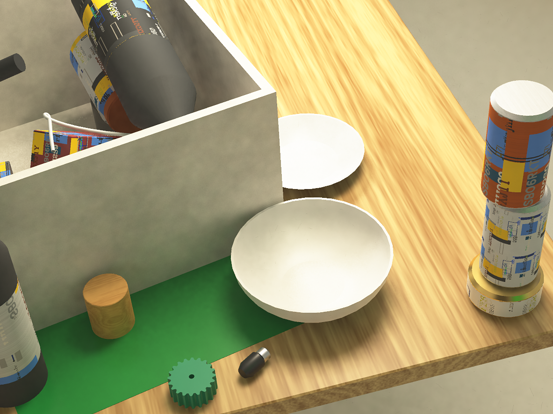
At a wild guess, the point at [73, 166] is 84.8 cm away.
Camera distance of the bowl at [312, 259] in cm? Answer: 123.3
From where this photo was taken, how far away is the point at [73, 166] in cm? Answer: 106
